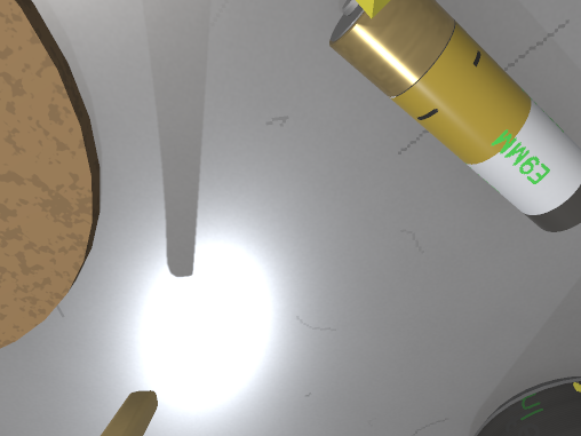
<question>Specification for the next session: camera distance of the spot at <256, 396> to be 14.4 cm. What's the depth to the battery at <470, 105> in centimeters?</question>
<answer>7.1 cm</answer>
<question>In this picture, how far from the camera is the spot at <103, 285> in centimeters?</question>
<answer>10.7 cm</answer>
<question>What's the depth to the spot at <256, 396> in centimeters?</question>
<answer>12.2 cm</answer>
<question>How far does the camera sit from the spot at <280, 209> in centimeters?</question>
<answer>9.7 cm</answer>
